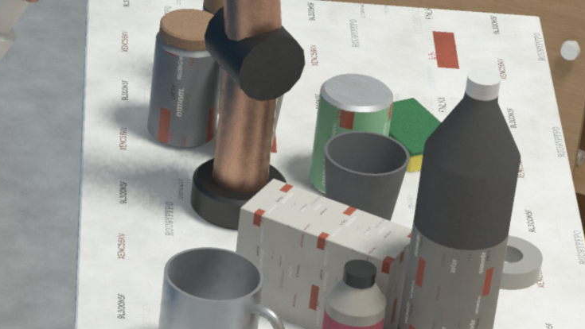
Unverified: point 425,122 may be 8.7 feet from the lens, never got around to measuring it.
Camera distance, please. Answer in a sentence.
The distance from the camera to point 425,122 is 11.3 feet.
